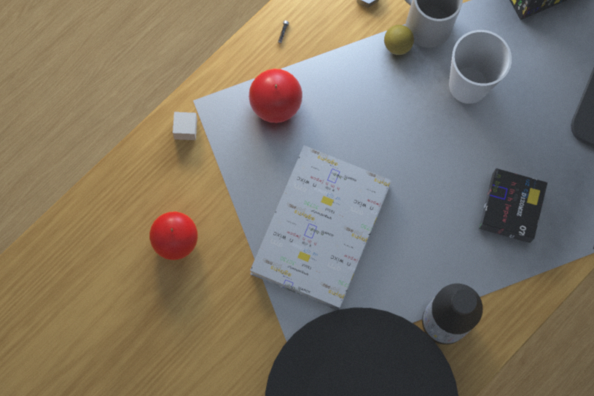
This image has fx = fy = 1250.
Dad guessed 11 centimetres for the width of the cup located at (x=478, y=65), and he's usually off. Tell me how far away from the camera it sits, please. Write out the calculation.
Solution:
Actual size ≈ 10.3 cm
Edge pixels: (449, 89), (501, 38)
Apparent size = √((501 - 449)² + (89 - 38)²) = 73 px
Depth = focal length · actual size / apparent size = 1250 · 10.3 / 73 = 176.4 cm
